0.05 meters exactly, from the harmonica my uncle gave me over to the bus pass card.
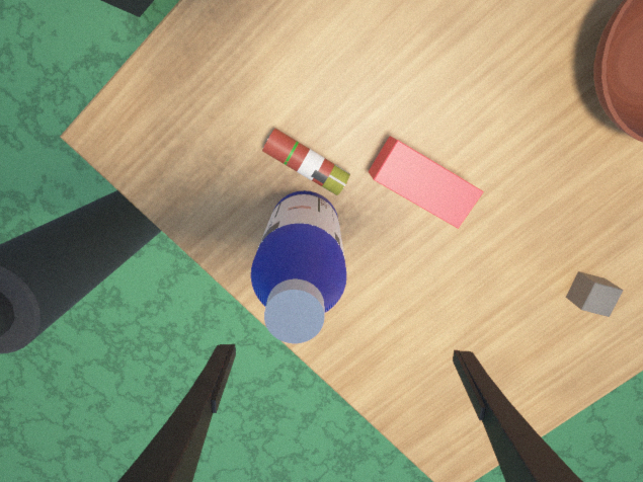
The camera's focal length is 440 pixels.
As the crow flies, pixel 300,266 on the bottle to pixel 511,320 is 0.261 meters.
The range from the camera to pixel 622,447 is 1.4 meters.
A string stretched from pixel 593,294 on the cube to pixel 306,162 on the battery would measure 0.266 meters.
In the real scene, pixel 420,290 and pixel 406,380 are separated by 0.096 meters, point to point.
